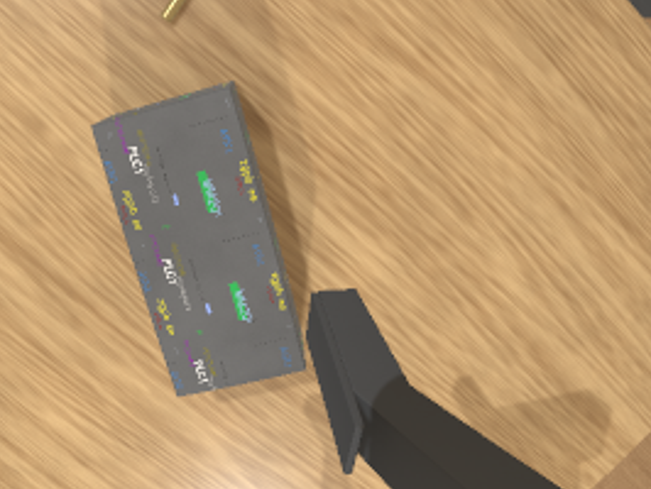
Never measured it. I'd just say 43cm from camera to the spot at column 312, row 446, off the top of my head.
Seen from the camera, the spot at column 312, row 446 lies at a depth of 40.6cm.
